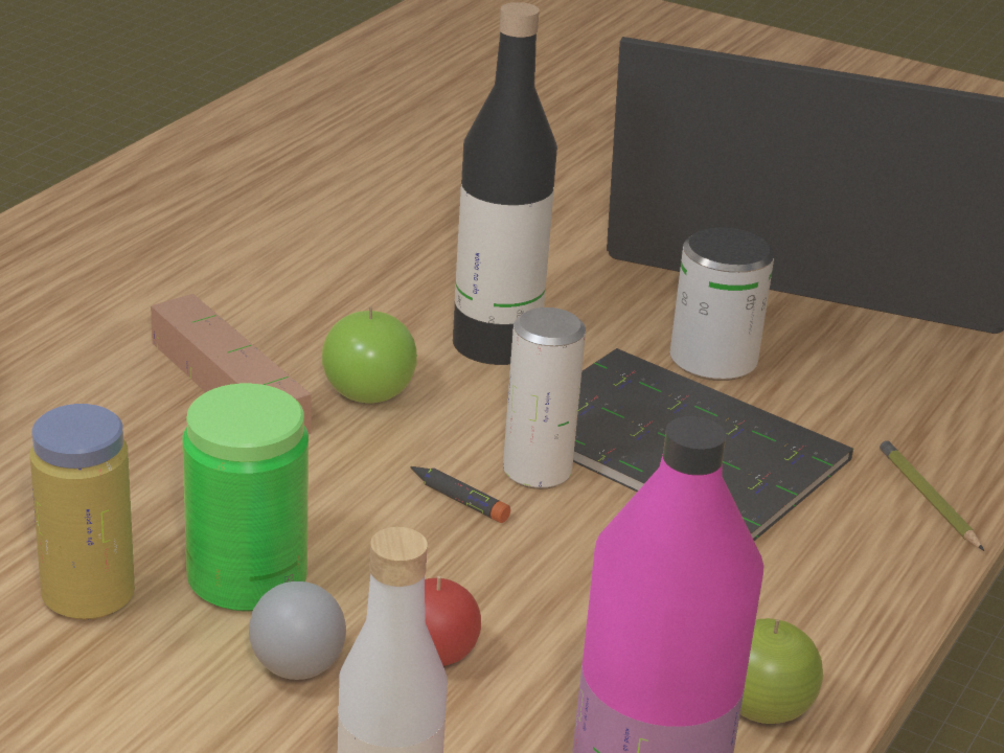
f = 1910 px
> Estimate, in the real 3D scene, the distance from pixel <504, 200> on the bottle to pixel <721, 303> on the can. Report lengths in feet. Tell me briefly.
Straight line: 0.6 ft.
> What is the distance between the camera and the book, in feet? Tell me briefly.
5.1 ft, roughly.
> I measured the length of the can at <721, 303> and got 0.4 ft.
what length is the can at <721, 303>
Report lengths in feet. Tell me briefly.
0.4 ft, going by the figure you gave.
